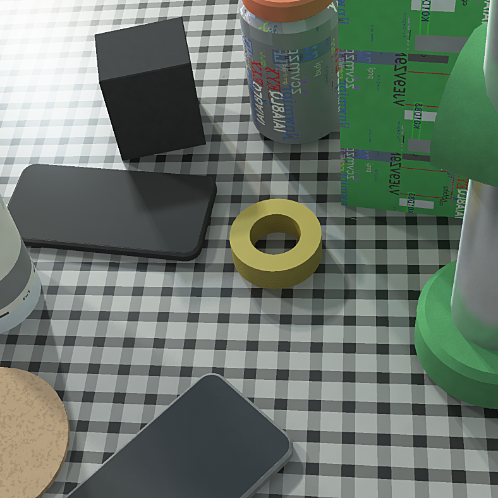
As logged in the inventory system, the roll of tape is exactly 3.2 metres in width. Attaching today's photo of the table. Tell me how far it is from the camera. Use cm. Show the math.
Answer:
3.2 metres can't be right, so I'll go by the picture.
Physical span ≈ 5.6 cm
Edges: (231, 245), (321, 241)
Span in pixels = √((321 - 231)² + (245 - 241)²) = 90 px
Focal length ≈ 910 px
Depth = focal length × physical span / span in pixels = 910 × 5.6 / 90 = 56.6 cm
